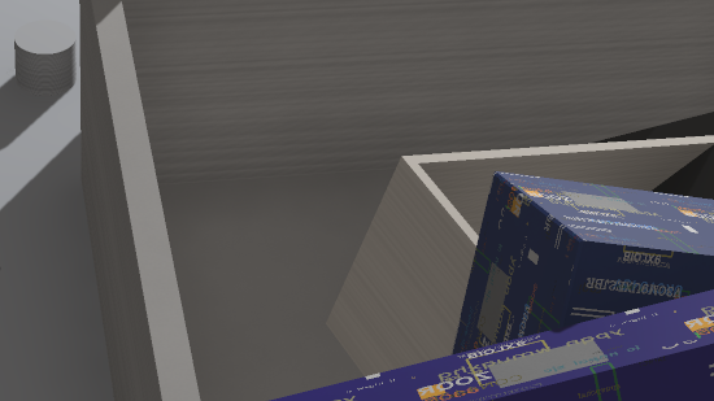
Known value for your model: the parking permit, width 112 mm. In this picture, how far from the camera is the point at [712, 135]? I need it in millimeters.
Roughly 728 mm
